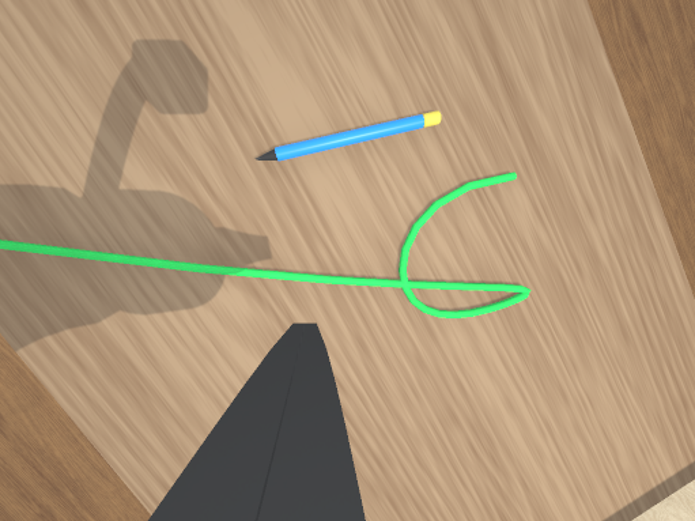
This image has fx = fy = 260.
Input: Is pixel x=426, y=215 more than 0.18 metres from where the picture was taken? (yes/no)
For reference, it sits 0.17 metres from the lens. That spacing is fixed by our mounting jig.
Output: No.
